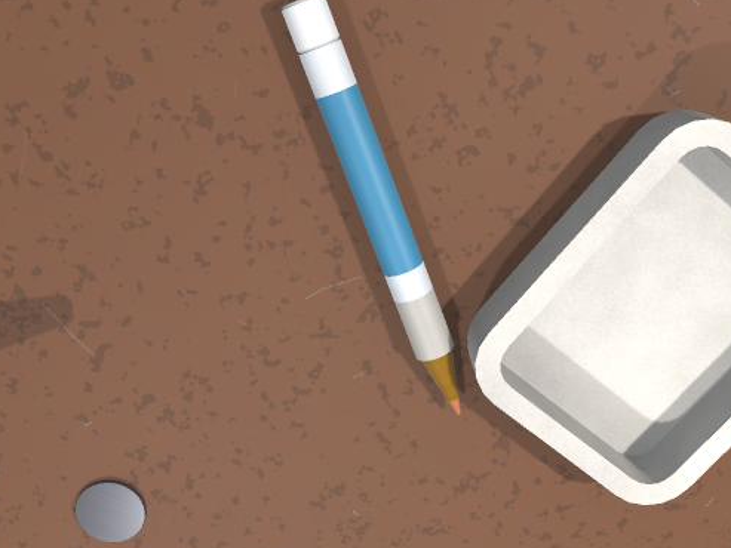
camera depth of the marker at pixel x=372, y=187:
10.3 inches.
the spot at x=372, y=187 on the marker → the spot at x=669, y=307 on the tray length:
4.2 inches.
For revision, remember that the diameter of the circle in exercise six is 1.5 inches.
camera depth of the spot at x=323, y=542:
12.4 inches.
